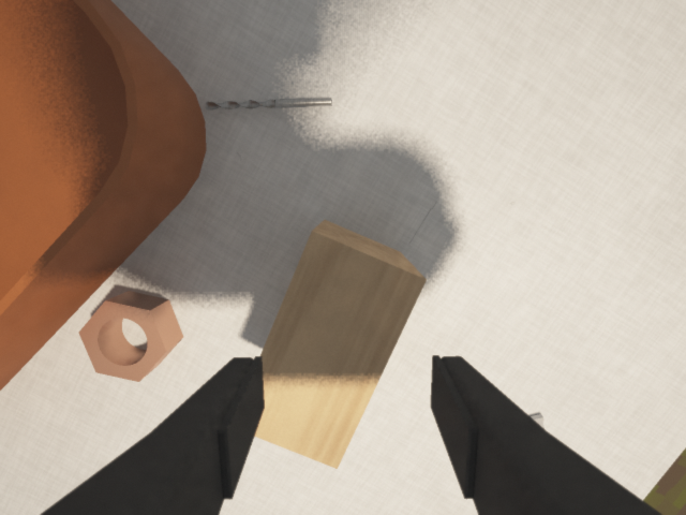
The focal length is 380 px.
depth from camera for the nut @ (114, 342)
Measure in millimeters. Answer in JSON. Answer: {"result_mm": 200}
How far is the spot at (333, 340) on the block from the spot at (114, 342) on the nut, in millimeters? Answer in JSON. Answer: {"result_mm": 135}
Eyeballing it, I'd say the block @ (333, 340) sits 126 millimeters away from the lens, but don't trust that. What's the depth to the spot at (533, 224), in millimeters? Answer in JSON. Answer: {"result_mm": 197}
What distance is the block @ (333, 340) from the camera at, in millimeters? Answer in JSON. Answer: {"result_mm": 136}
